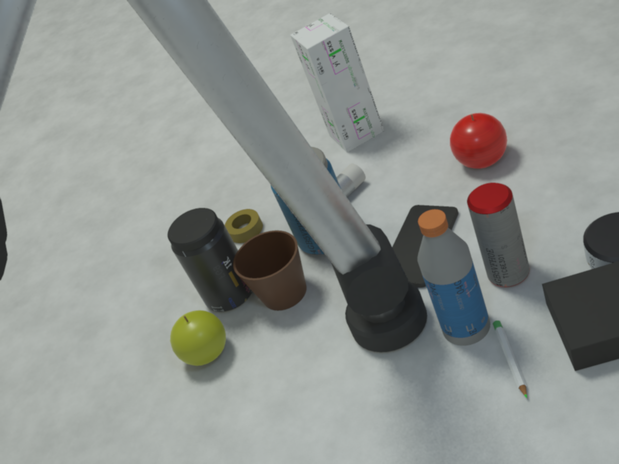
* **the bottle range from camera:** 938 millimeters
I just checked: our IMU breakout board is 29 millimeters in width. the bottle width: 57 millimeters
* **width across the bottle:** 57 millimeters
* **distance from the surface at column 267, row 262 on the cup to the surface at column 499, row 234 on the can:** 343 millimeters
